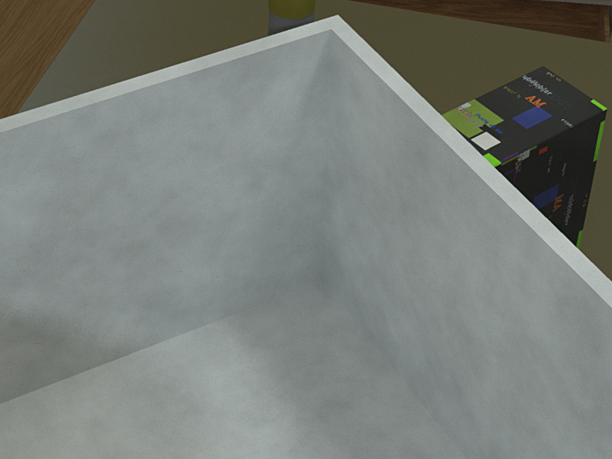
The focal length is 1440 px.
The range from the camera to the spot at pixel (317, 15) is 129.1 cm.
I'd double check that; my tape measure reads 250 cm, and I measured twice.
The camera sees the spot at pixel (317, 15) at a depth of 250 cm.
